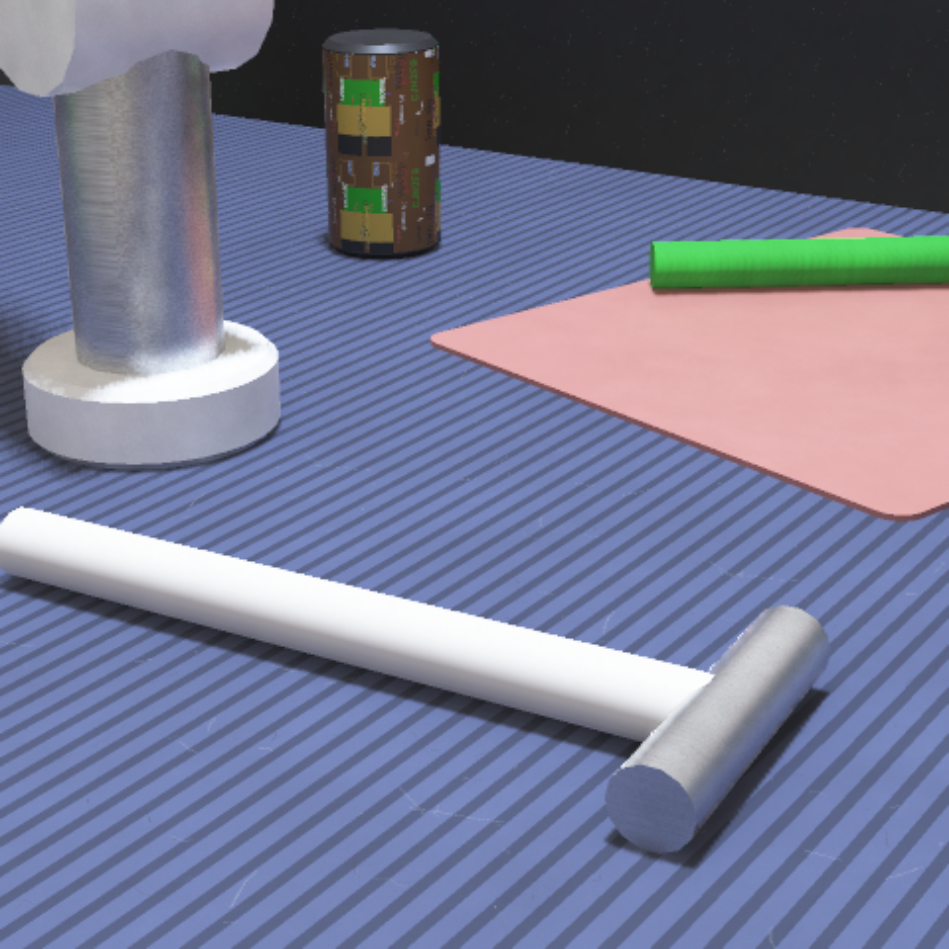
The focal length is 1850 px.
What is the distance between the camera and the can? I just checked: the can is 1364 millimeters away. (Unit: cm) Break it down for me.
Depth ≈ 136.4 cm (as stated)
So the depth is 136.4 cm.
